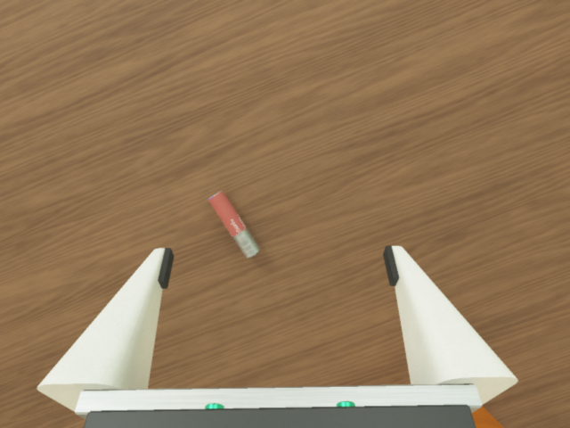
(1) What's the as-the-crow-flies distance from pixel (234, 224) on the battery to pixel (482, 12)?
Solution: It's about 18.9 cm.
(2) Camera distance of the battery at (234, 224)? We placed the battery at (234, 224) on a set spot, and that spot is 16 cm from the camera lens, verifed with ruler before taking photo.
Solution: The answer is 16 cm.
